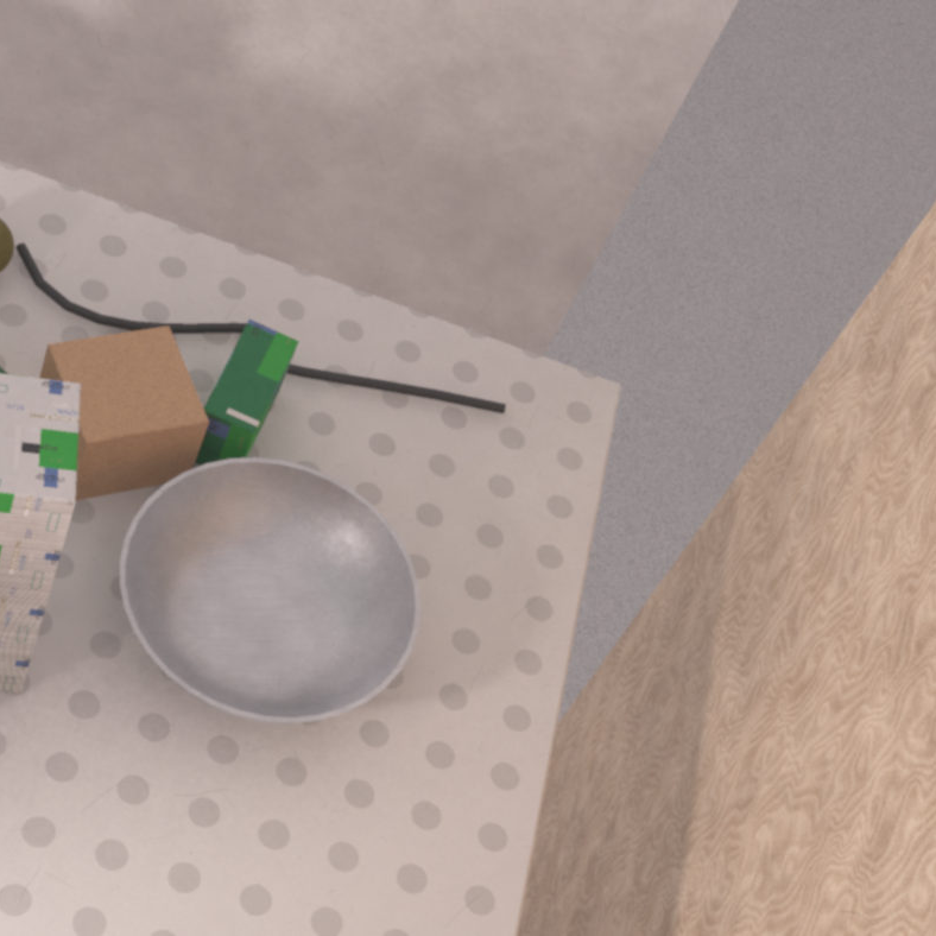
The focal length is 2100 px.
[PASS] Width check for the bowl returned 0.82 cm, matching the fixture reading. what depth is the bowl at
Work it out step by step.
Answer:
0.82 cm can't be right, so I'll go by the picture.
True size ≈ 16.7 cm
Endpoints: (121, 590), (418, 590)
Size in the image = 418 - 121 = 297 px
Depth = focal length * true size / size in the image = 2100 * 16.7 / 297 = 118.1 cm
